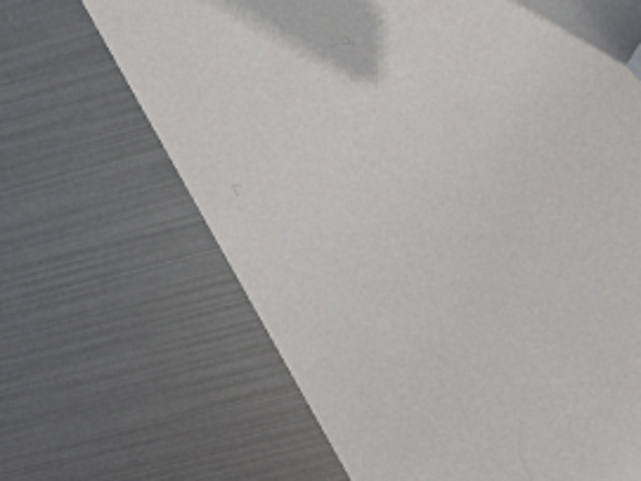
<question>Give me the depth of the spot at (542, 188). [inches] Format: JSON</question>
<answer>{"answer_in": 7.5}</answer>
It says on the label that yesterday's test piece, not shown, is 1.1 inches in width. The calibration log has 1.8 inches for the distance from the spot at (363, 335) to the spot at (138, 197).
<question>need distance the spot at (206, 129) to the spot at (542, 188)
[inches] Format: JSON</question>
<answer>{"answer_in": 2.2}</answer>
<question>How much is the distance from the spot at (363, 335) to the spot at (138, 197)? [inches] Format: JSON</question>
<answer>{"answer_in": 1.8}</answer>
